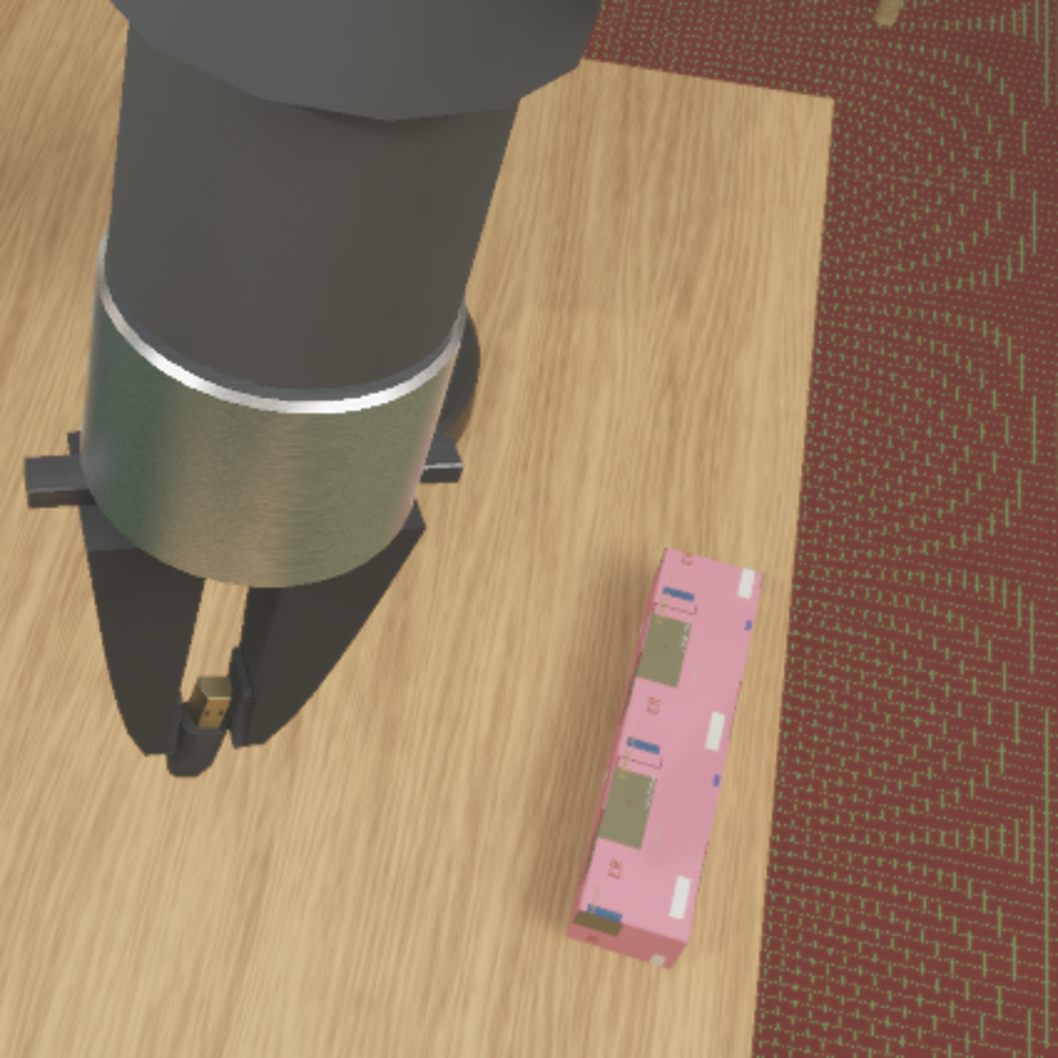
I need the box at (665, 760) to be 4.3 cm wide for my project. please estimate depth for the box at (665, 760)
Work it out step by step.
Physical size ~ 4.7 cm
Edges: (614, 745), (723, 771)
Apparent size = sqrt((723 - 614)**2 + (771 - 745)**2) = 112 px
Focal length ~ 1770 px
Depth = focal length * physical size / apparent size = 1770 * 4.7 / 112 = 74.3 cm
